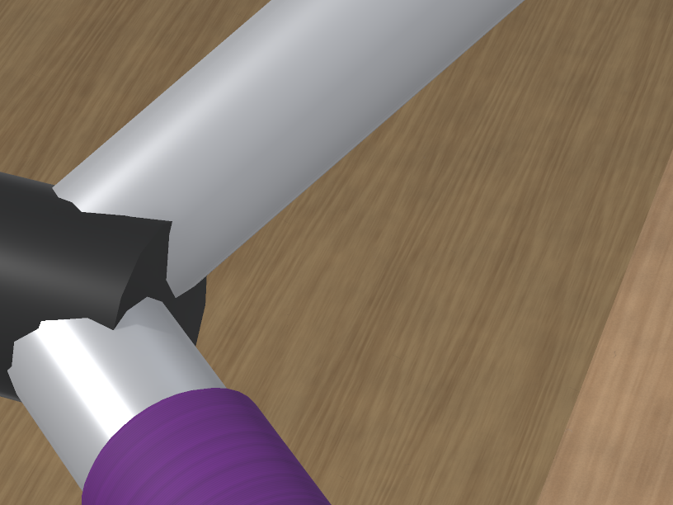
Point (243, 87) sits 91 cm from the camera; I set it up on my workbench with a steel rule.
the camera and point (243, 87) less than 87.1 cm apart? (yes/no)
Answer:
no
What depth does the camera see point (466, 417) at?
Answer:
282.5 cm from the camera.
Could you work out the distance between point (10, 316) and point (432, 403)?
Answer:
I get 196.5 cm.
